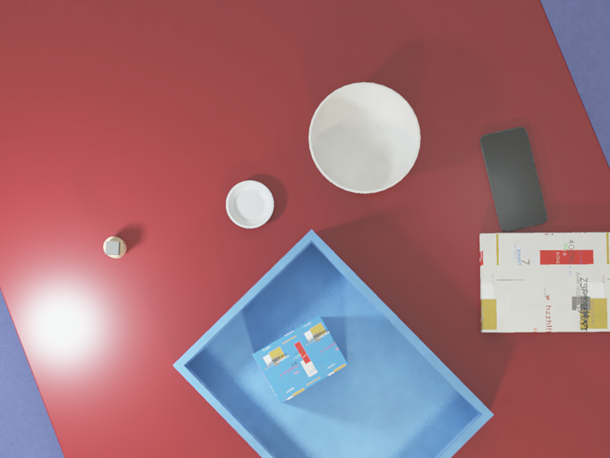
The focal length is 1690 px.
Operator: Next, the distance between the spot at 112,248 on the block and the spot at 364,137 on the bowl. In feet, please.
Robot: 1.4 feet
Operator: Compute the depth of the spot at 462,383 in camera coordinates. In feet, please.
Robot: 8.5 feet
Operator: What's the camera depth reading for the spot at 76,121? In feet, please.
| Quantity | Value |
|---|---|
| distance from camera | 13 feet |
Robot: 13 feet
